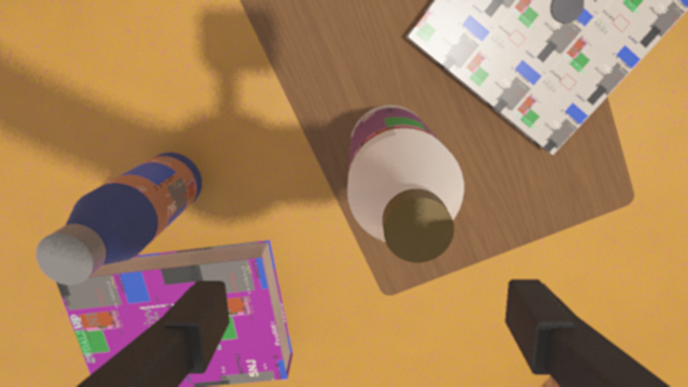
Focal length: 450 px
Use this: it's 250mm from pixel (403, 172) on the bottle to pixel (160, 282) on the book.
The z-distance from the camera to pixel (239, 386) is 443mm.
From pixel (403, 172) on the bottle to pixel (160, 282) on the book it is 250mm.
